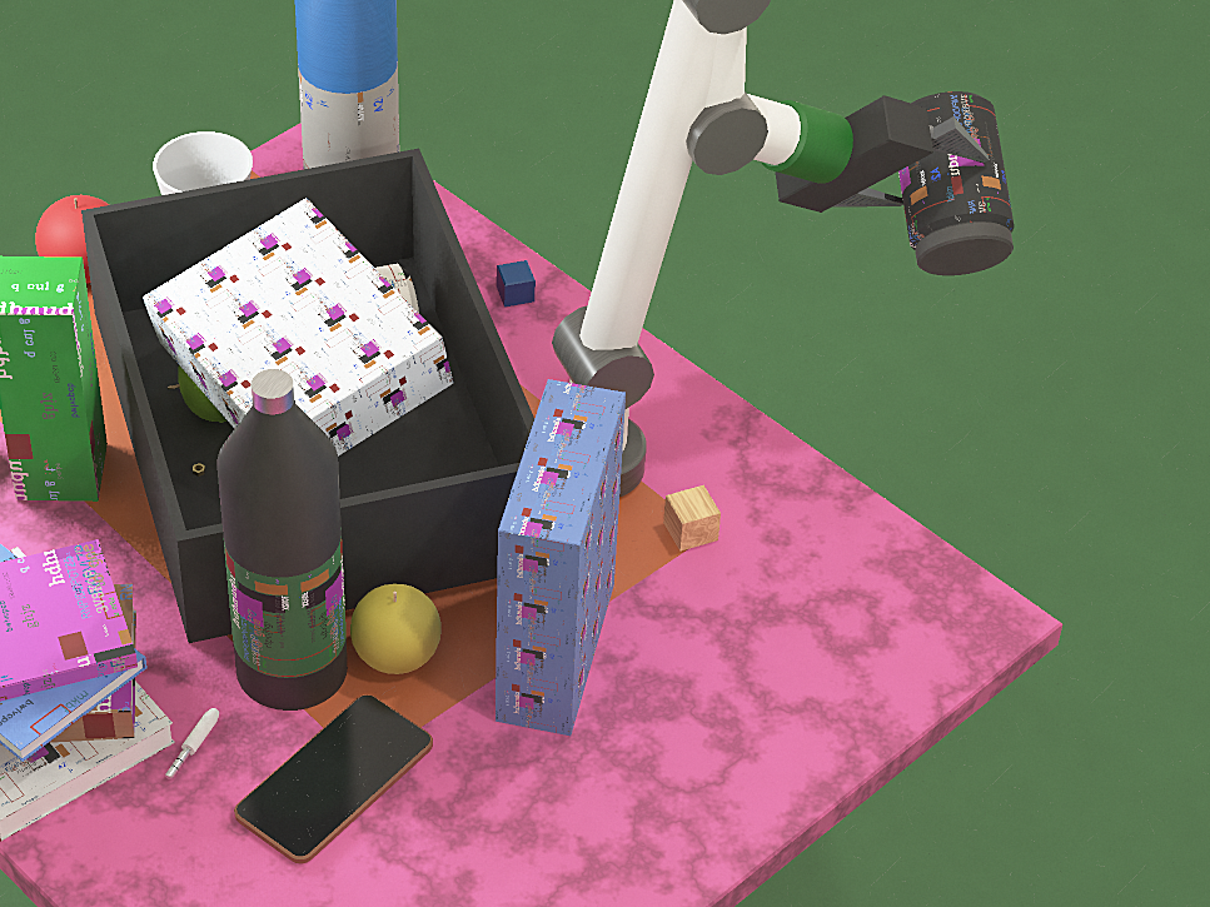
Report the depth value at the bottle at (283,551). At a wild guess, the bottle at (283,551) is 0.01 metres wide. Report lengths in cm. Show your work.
Real span ≈ 8.5 cm
Opposite edges: (225, 542), (341, 537)
Span in pixels = √((341 - 225)² + (542 - 537)²) = 116 px
Focal length ≈ 2770 px
Distance from the camera = focal length × real span / span in pixels = 2770 × 8.5 / 116 = 203.0 cm
